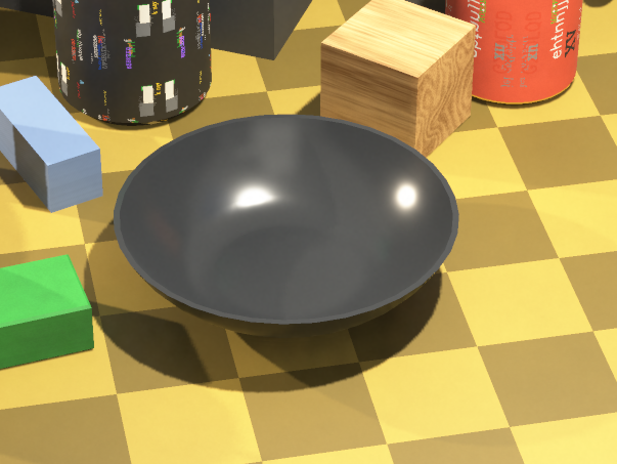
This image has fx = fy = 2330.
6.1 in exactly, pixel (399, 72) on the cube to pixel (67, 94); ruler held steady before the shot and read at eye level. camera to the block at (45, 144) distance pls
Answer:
Roughly 38.5 in
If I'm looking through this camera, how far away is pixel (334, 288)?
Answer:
Roughly 36.9 in
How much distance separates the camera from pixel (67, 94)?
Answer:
Roughly 40.8 in
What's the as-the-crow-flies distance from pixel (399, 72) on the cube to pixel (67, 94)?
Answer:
6.1 in
